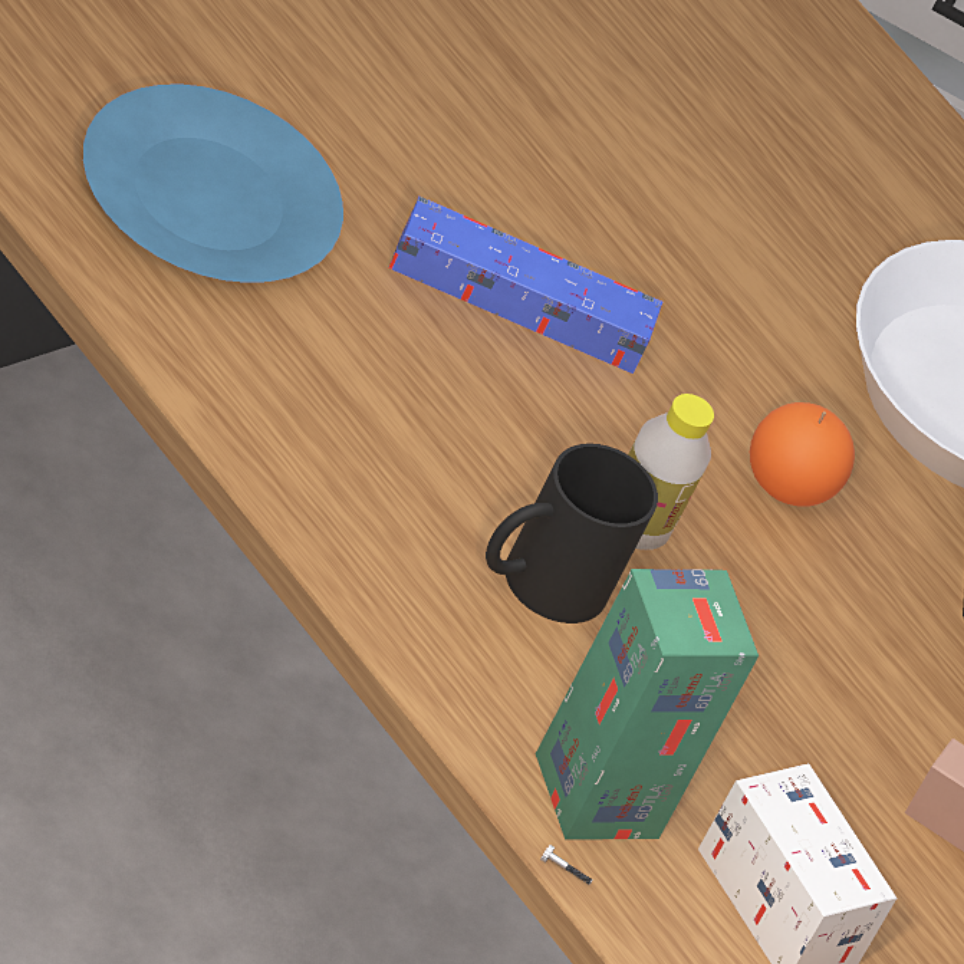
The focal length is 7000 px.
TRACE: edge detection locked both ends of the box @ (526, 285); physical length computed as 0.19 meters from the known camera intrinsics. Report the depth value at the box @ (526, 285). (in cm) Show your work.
Actual span = 19.0 cm (given)
Opposite edges: (402, 231), (650, 339)
Apparent span = sqrt((650 - 402)^2 + (339 - 231)^2) = 270 px
Distance = focal length * actual span / apparent span = 7000 * 19.0 / 270 = 492.6 cm
